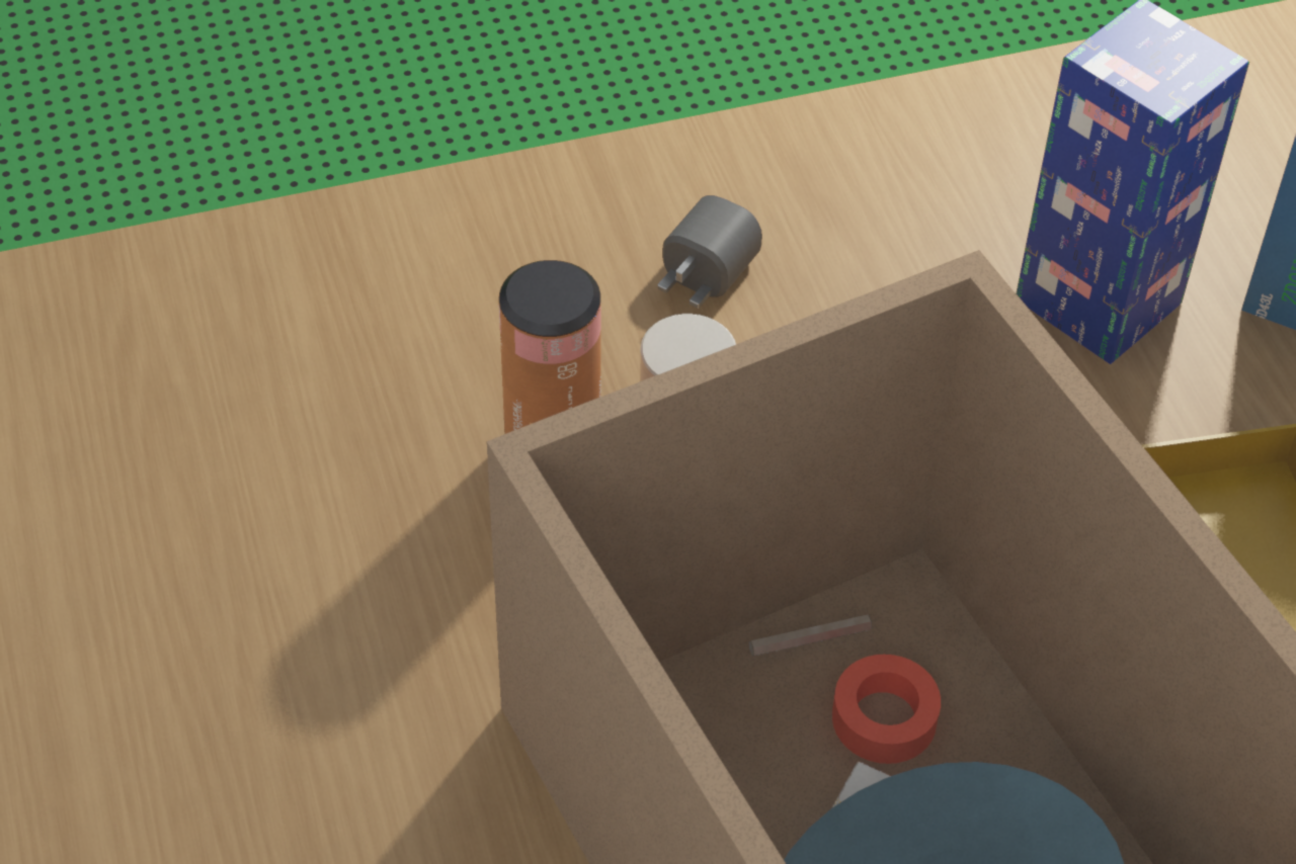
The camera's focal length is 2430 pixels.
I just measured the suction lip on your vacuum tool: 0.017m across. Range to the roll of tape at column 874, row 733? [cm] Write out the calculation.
Actual size ≈ 5.3 cm
Edge pixels: (834, 698), (938, 719)
Size in pixels = √((938 - 834)² + (719 - 698)²) = 106 px
Distance from the camera = focal length · actual size / size in pixels = 2430 · 5.3 / 106 = 121.5 cm
